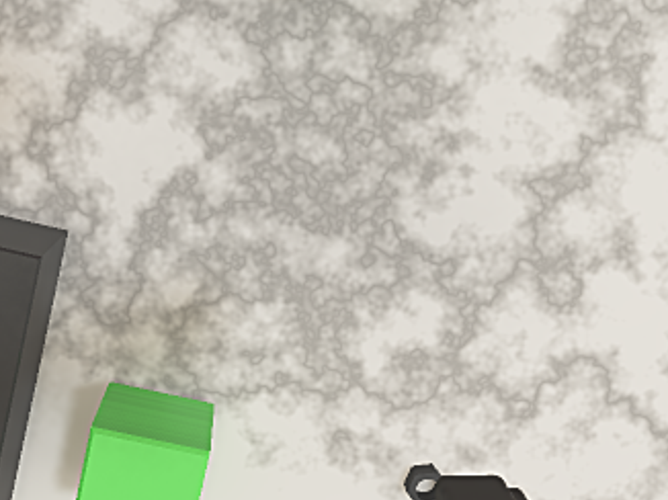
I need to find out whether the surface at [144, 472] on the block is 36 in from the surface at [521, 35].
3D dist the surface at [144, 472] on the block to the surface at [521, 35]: 7.3 in
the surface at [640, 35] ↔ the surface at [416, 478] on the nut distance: 6.7 in
